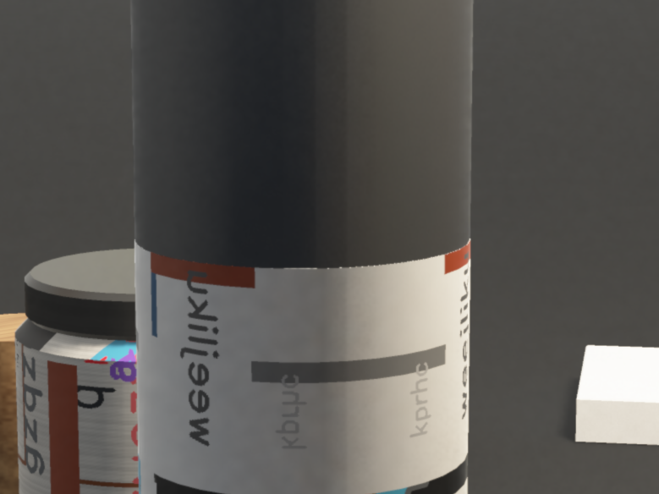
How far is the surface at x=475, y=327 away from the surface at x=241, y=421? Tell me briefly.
Roughly 636 mm.
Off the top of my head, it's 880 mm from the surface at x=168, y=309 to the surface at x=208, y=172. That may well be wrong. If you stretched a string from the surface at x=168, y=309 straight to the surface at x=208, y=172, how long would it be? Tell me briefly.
Around 39 mm, point to point.
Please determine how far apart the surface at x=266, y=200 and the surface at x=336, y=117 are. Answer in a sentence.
It comes to 26 mm.
